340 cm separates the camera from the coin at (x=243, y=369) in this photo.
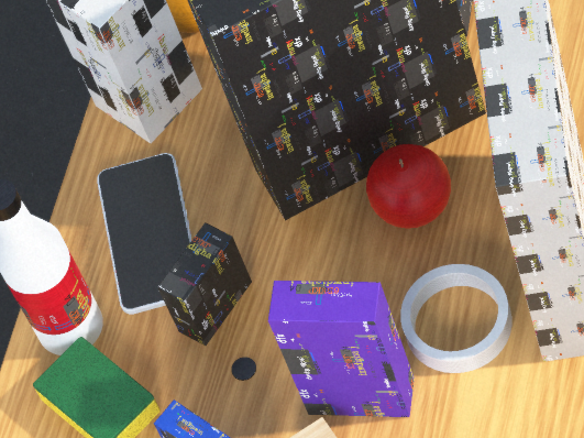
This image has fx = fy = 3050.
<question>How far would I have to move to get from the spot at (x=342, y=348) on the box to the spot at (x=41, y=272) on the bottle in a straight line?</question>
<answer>35 cm</answer>
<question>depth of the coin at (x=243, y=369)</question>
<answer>340 cm</answer>
